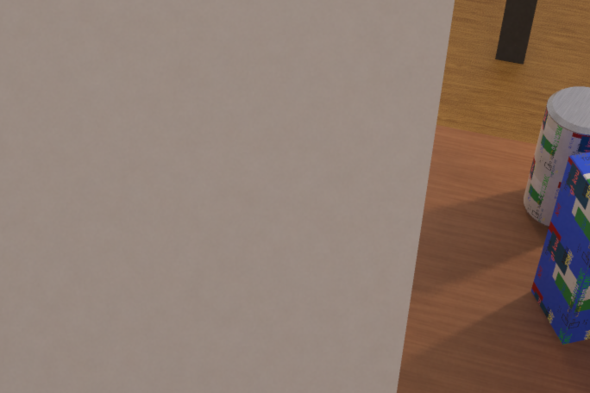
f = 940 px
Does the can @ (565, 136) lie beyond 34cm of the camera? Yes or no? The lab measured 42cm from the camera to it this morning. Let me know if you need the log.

yes

